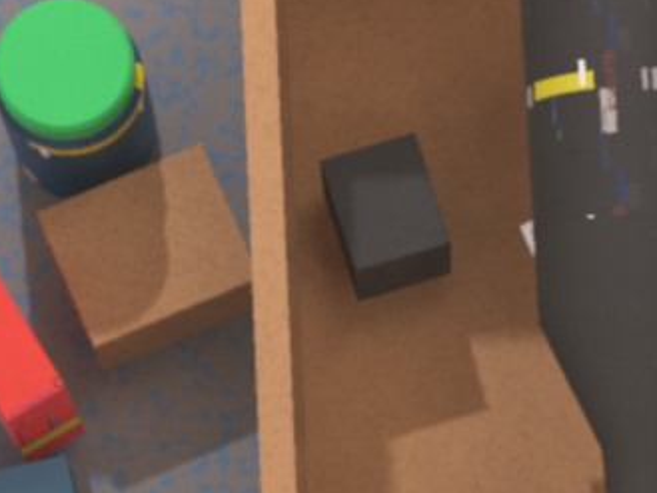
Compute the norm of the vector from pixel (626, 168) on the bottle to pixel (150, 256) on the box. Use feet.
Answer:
0.8 feet
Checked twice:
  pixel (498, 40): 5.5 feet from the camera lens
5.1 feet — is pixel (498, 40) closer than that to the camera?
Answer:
No
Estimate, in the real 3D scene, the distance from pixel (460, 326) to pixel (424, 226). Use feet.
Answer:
0.2 feet
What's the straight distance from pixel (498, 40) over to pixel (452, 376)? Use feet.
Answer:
0.5 feet
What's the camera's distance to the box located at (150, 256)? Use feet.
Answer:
5.3 feet
